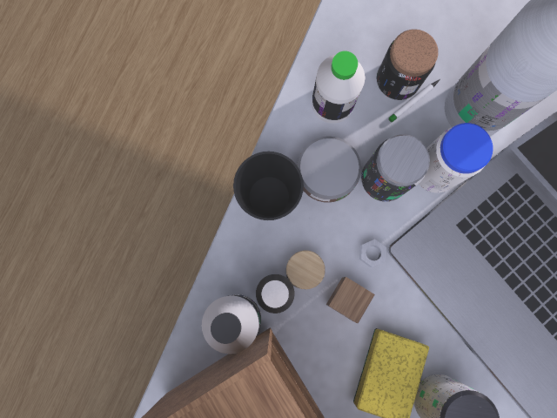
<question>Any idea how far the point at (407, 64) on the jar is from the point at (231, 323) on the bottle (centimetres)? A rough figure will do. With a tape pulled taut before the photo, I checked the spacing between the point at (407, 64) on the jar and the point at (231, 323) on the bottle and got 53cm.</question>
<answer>53cm</answer>
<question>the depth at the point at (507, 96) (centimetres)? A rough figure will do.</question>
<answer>86cm</answer>
